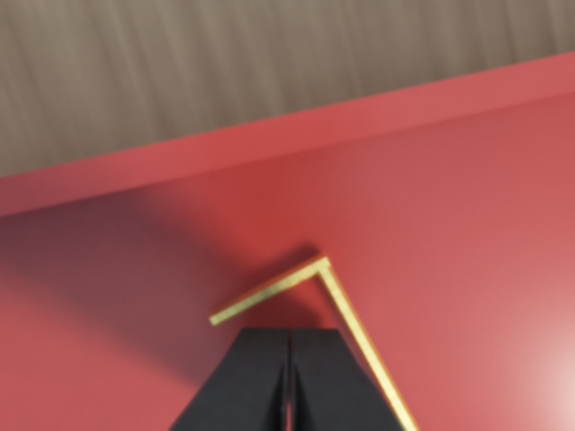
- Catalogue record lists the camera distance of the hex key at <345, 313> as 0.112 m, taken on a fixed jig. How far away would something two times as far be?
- 0.224 m
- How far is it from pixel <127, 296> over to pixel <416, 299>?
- 0.073 m
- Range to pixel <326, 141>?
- 0.076 m
